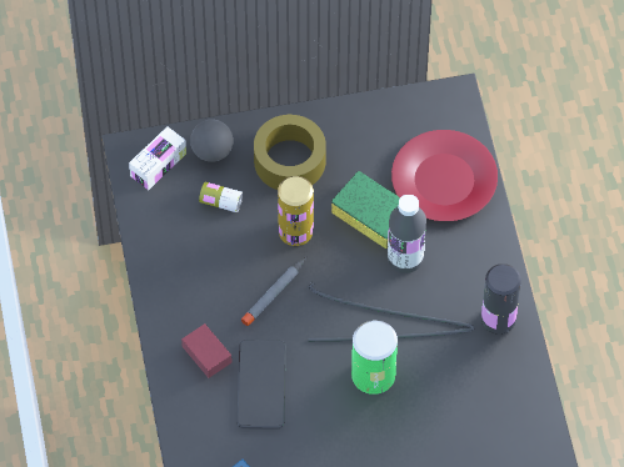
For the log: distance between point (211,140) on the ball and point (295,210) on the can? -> about 21 cm
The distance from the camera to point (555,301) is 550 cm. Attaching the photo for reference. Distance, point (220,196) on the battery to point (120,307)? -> about 102 cm
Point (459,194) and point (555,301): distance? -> about 99 cm
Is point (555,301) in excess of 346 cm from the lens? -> yes
